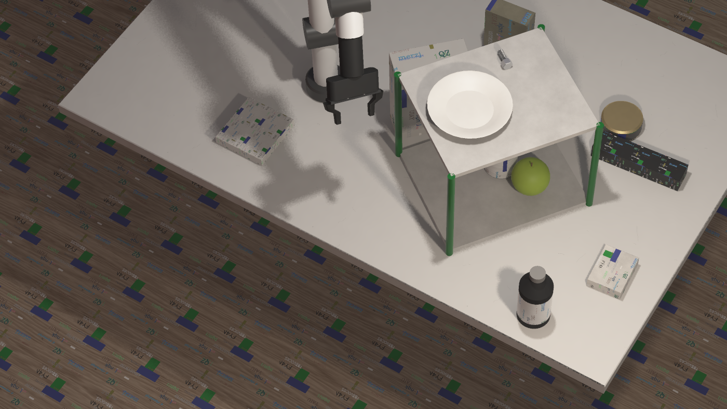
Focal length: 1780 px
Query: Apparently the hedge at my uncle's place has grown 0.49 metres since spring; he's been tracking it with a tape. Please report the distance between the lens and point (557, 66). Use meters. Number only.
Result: 3.41
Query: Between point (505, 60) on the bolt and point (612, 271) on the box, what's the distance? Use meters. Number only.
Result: 0.46
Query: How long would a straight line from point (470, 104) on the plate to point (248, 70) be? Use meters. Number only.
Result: 0.6
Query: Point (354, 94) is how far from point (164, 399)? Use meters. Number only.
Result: 1.17
